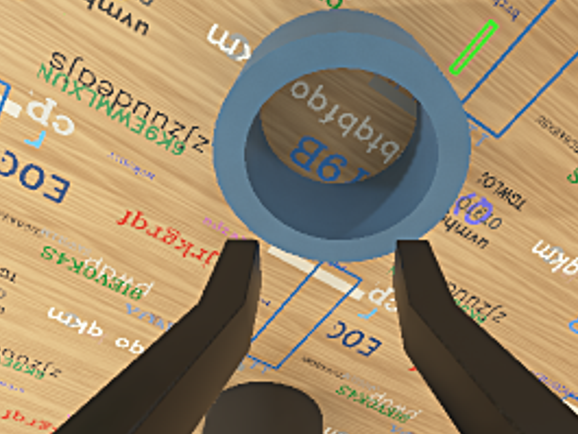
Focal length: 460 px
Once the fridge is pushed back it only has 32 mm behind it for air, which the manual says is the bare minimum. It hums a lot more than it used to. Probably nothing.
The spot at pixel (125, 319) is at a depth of 306 mm.
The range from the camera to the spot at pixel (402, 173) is 213 mm.
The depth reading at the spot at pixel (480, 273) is 265 mm.
